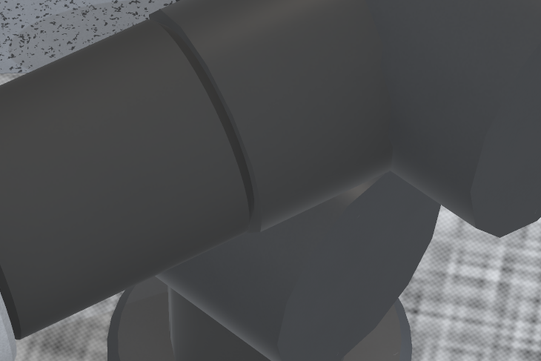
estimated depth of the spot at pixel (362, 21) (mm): 698
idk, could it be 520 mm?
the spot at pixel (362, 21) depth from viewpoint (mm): 698
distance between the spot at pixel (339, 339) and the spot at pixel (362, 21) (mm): 248
